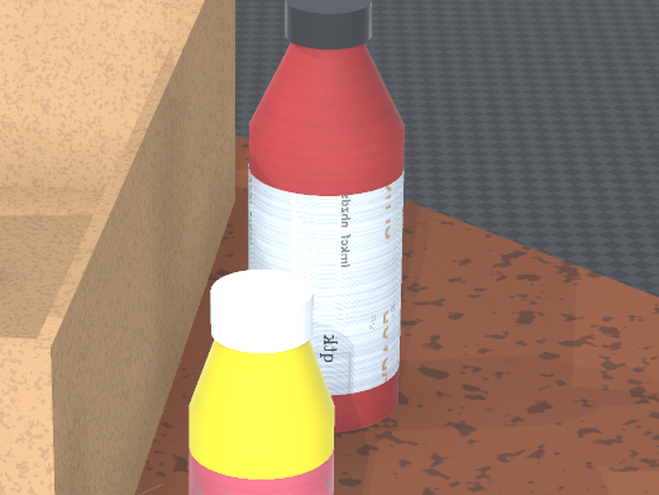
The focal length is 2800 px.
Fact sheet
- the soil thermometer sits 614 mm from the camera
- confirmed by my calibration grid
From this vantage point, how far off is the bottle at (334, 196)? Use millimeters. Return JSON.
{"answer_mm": 971}
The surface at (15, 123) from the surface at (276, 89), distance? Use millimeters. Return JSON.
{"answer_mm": 250}
